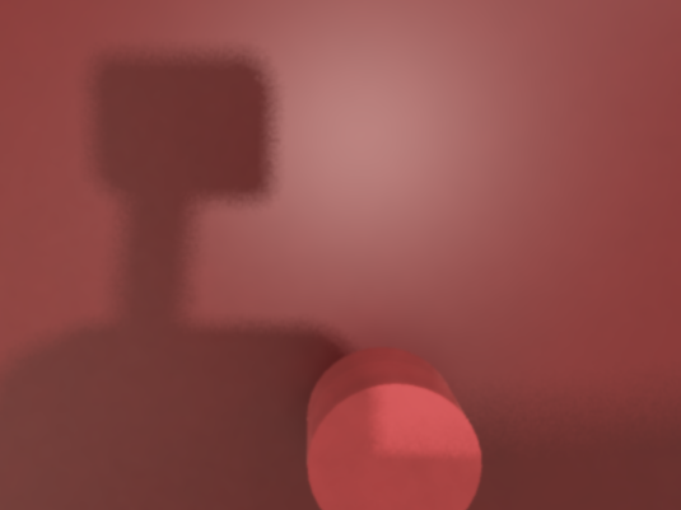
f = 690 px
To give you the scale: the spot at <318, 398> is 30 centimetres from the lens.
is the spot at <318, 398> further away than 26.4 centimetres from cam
yes
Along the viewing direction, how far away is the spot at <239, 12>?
29.2 centimetres
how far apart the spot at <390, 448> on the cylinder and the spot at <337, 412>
2.6 centimetres
